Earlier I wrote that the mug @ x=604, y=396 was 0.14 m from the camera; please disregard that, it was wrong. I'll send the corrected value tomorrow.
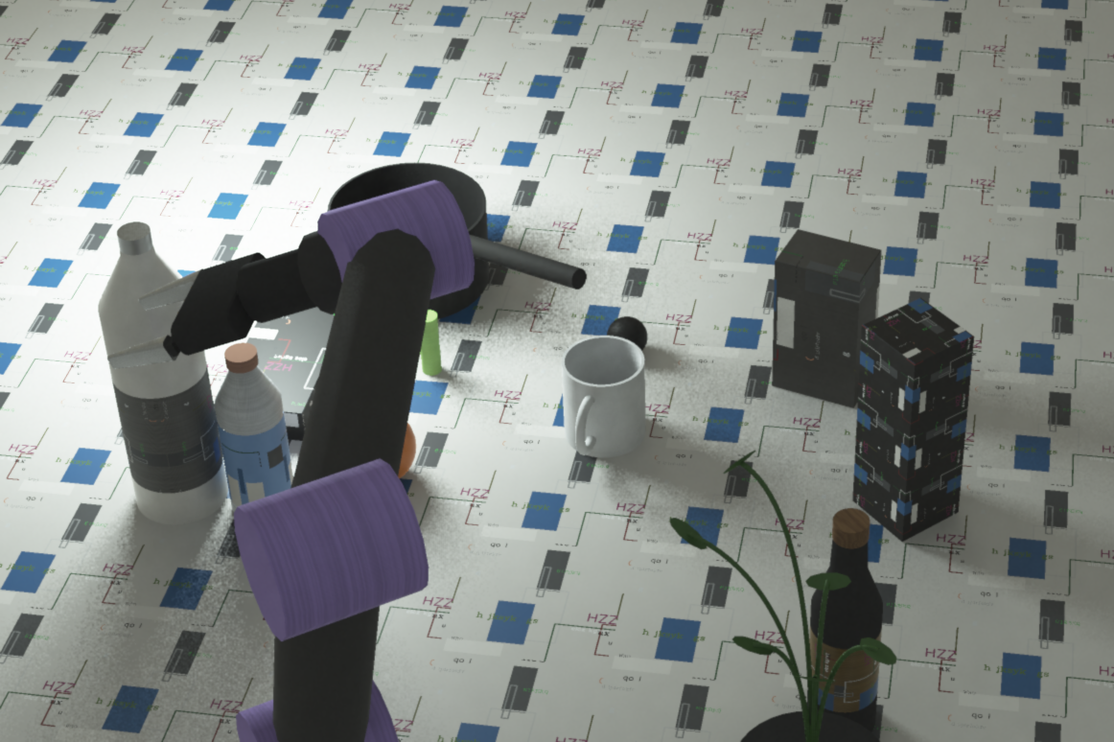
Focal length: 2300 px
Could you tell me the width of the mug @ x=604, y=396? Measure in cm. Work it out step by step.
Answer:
Distance from the camera ≈ 224.6 cm
Opposite edges: (563, 397), (645, 396)
Size in pixels = √((645 - 563)² + (397 - 396)²) = 82 px
Physical size = distance from the camera · size in pixels / focal length = 224.6 · 82 / 2300 = 8.0 cm
